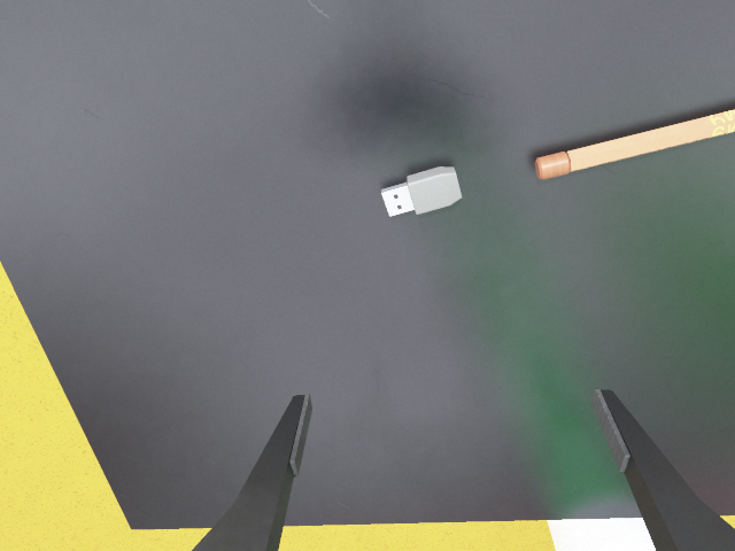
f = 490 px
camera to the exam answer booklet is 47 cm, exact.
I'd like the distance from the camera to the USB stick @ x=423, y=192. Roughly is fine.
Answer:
Around 21 cm.
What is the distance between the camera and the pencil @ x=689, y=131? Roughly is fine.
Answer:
Around 19 cm.
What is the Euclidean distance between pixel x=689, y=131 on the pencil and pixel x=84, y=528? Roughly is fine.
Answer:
Around 248 cm.
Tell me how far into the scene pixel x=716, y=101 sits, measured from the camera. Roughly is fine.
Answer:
Around 19 cm.
